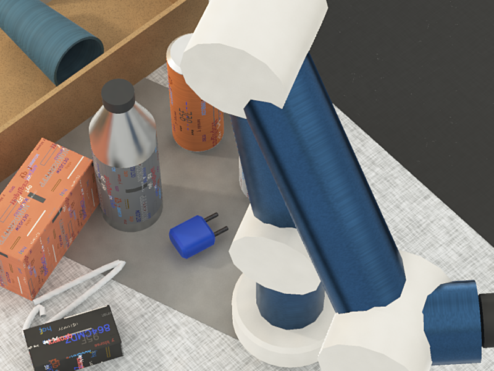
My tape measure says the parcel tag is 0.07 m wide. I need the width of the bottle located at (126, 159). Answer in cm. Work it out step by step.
Distance from the camera: about 149.9 cm
Endpoints: (92, 158), (158, 151)
Size in pixels = sqrt((158 - 92)^2 + (158 - 151)^2) = 66 px
Focal length: about 1600 px
True size = distance from the camera * size in pixels / focal length = 149.9 * 66 / 1600 = 6.2 cm
